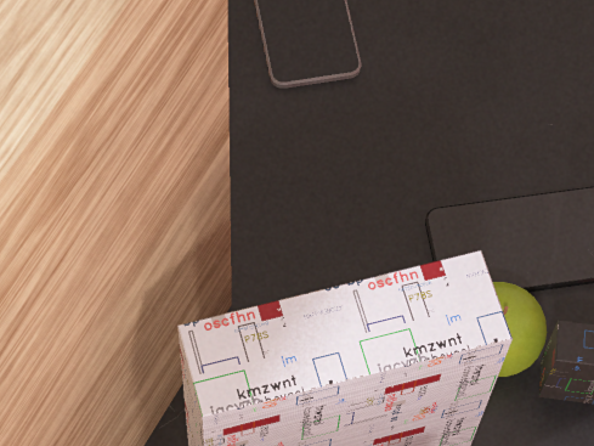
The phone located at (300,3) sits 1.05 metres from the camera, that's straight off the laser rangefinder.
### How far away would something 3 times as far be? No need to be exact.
3.15 metres

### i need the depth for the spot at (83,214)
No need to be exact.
0.64 metres

